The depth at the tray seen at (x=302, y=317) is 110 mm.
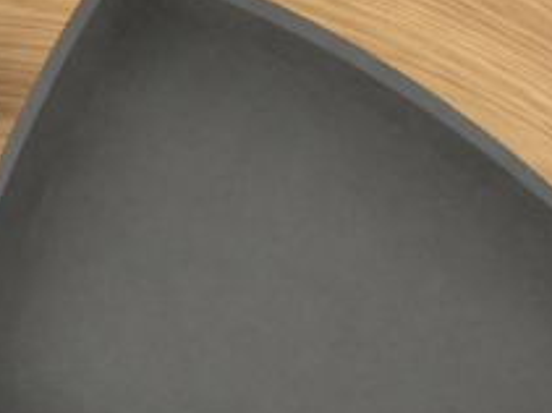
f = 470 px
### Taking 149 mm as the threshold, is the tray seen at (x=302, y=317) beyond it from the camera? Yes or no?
No

